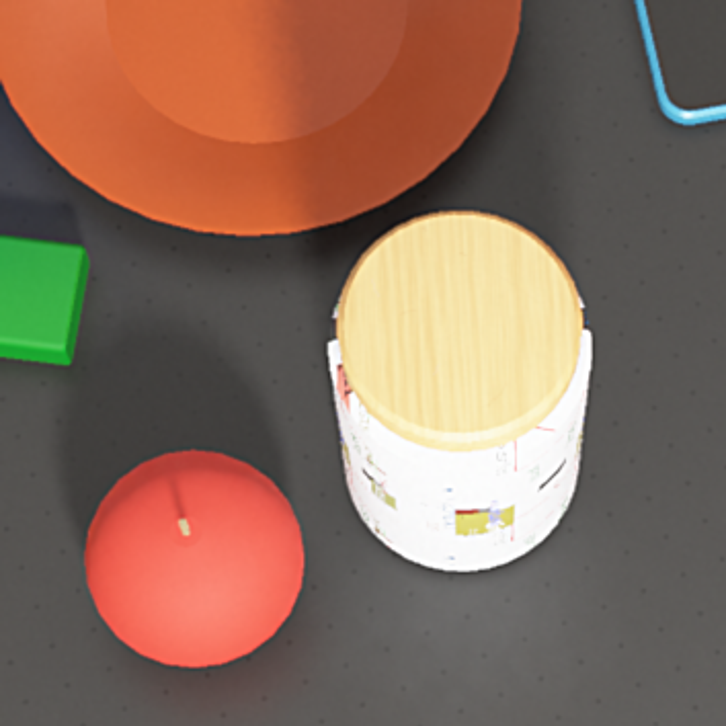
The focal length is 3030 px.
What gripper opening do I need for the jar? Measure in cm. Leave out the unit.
7.4

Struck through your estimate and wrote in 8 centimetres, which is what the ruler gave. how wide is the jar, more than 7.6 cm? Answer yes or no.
Yes

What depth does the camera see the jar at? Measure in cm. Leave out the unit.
95.1

